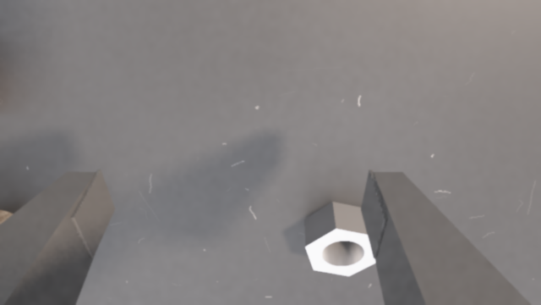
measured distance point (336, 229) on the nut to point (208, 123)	7.2 cm
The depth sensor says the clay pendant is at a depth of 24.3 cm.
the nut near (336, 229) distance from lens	16.5 cm
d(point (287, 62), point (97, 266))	16.9 cm
